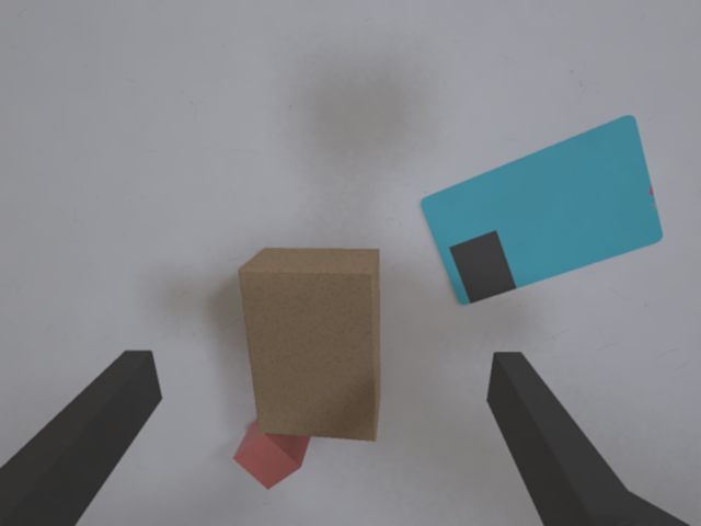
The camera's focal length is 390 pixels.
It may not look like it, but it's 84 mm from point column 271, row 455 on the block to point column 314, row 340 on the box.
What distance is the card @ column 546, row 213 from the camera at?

Approximately 181 mm

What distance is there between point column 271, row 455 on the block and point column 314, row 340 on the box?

84 mm

